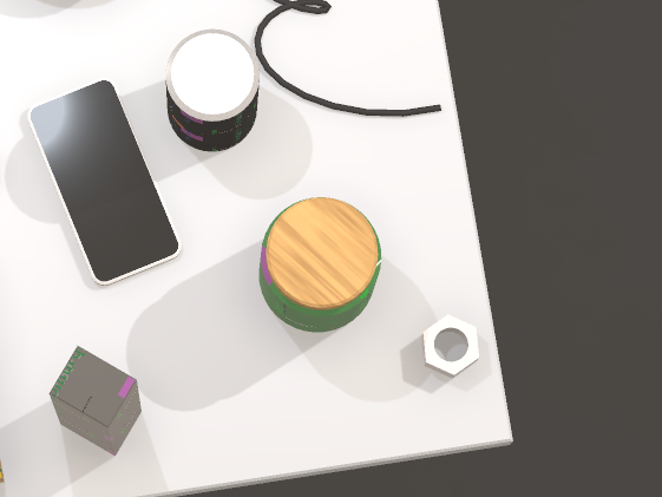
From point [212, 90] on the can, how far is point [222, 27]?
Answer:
0.14m
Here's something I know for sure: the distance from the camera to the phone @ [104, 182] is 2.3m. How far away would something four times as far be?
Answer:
9.2m
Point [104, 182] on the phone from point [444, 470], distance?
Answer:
0.69m
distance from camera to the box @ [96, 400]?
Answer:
2.11m
